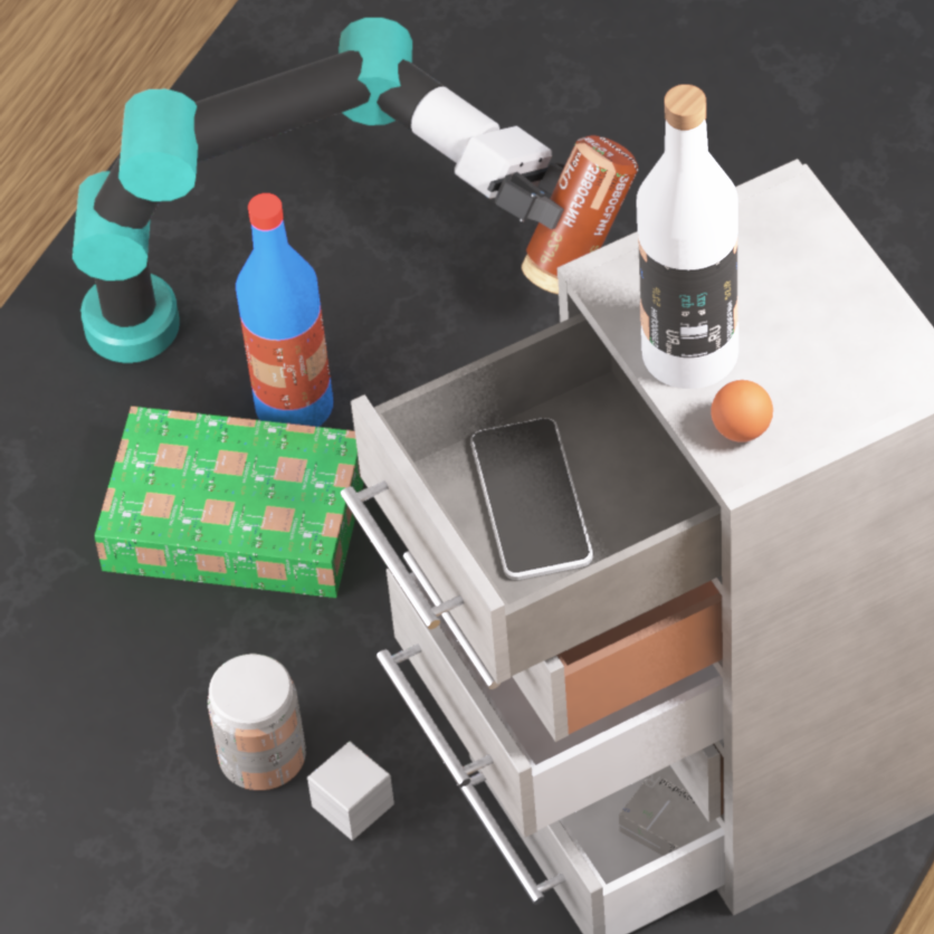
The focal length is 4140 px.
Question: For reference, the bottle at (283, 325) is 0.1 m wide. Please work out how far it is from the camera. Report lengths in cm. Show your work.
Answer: Real size: about 10.0 cm (from the question)
Opposite edges: (240, 317), (320, 306)
Apparent size = sqrt((320 - 240)^2 + (317 - 306)^2) = 81 px
Depth = focal length * real size / apparent size = 4140 * 10.0 / 81 = 511.1 cm
